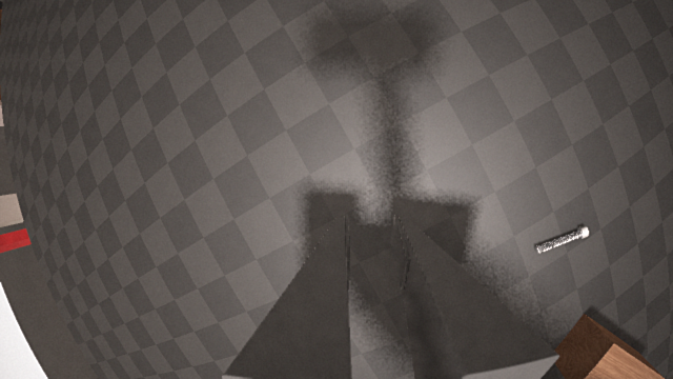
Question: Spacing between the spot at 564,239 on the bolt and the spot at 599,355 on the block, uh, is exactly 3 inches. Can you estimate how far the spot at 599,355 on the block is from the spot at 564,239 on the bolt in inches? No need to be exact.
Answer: 3 inches.

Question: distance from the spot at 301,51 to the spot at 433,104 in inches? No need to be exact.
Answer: 3 inches.

